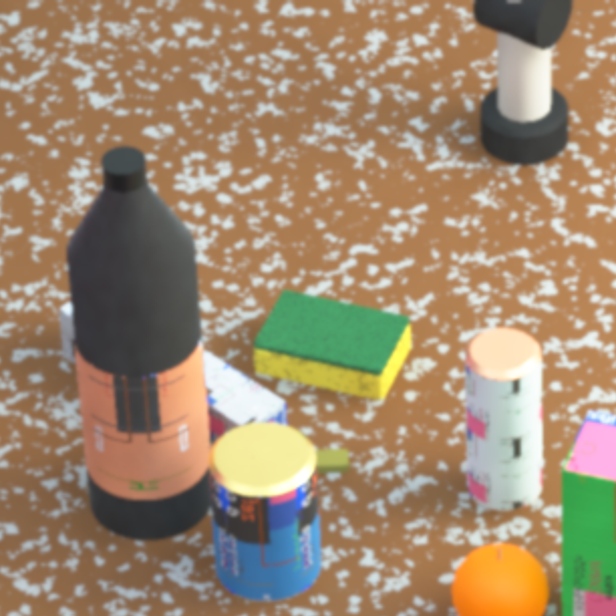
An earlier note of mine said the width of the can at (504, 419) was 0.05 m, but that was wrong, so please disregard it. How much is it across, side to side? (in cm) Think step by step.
Depth: about 353.5 cm
Edge pixels: (466, 419), (540, 419)
Size in pixels = 540 - 466 = 74 px
Focal length: about 5040 px
Physical size = depth * size in pixels / focal length = 353.5 * 74 / 5040 = 5.2 cm
